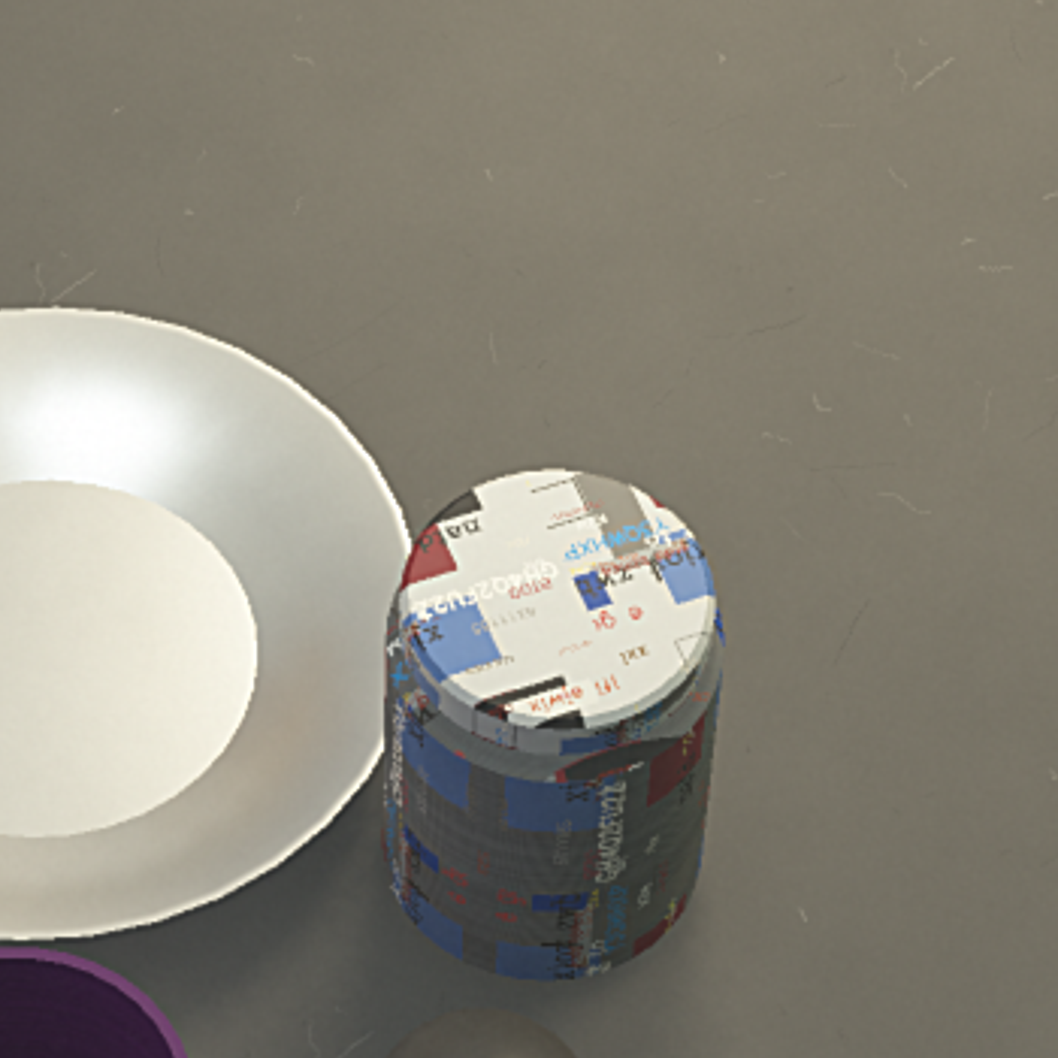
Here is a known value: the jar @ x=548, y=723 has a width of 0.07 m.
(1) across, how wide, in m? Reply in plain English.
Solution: The jar @ x=548, y=723 measures 0.07 m across.
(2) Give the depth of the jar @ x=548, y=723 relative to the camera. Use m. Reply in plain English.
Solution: The camera is separated from the jar @ x=548, y=723 by 1.09 m.
